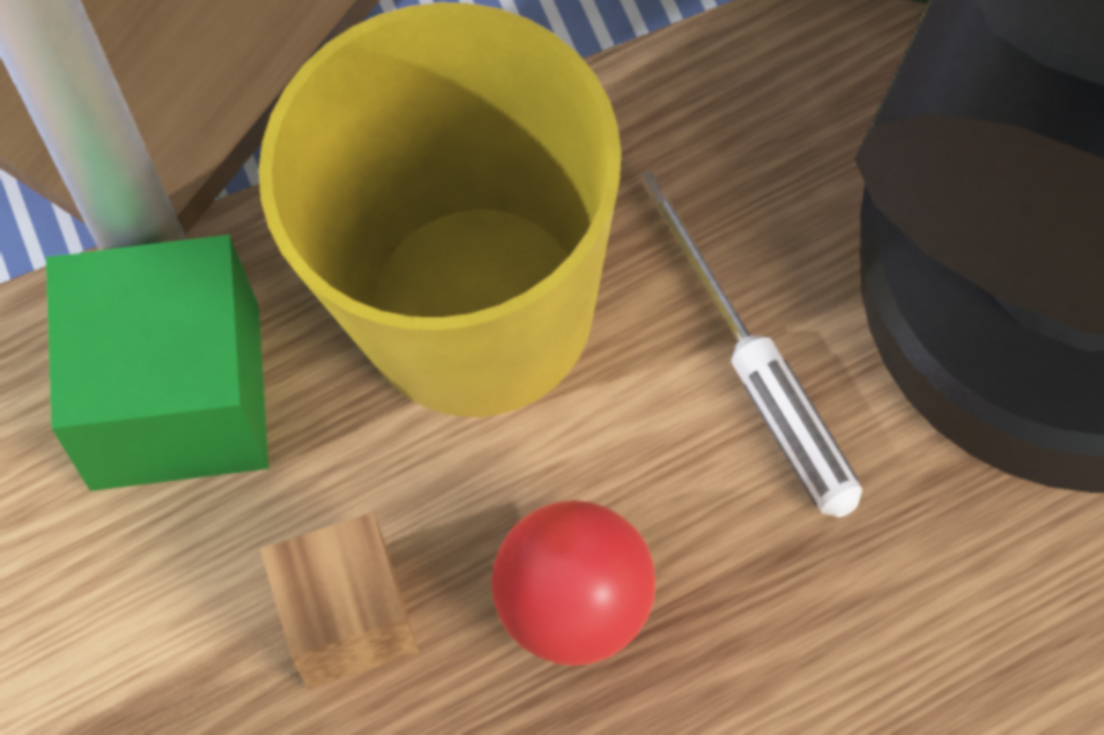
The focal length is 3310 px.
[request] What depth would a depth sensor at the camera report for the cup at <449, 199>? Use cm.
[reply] 86.2
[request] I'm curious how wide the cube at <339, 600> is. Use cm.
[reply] 2.9
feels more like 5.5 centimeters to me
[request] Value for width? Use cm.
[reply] 2.9
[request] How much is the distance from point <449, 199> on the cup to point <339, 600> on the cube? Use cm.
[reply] 11.7
